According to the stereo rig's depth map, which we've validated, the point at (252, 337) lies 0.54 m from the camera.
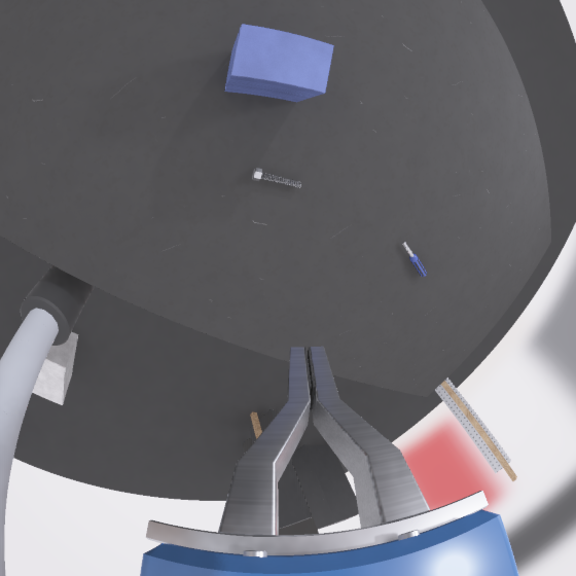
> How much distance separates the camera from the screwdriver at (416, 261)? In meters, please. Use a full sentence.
In camera coordinates, the screwdriver at (416, 261) has a depth of 0.54 m.
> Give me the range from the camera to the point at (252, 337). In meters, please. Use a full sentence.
The range from the camera to the point at (252, 337) is 0.54 m.
